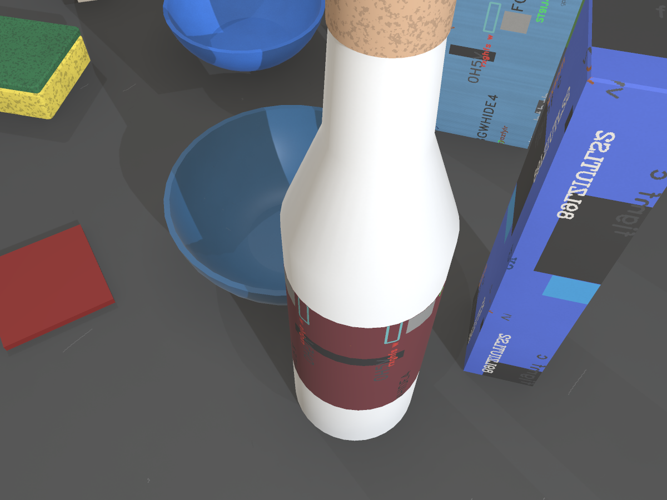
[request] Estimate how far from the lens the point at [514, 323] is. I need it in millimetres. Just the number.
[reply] 282
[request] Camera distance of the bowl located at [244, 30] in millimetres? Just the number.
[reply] 486
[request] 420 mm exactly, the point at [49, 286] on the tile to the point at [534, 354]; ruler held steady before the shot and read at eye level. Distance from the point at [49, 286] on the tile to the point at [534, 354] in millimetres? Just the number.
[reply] 420
